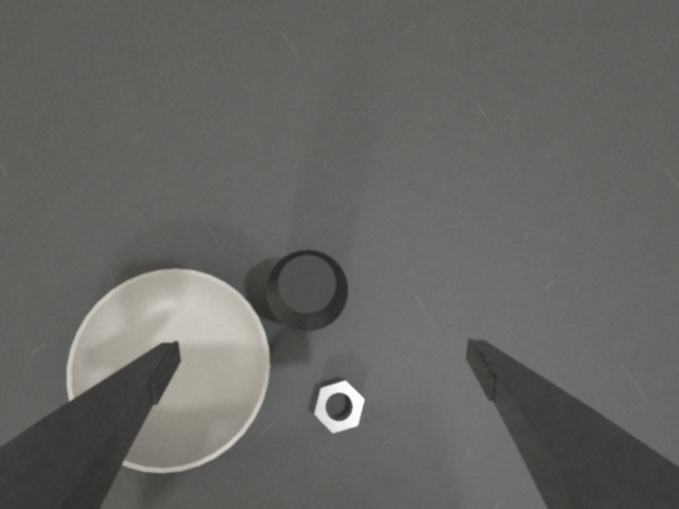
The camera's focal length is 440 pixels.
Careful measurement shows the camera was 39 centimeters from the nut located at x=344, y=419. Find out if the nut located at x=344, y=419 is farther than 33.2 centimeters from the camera yes
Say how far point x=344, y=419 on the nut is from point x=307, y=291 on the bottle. I get 16.8 centimeters.
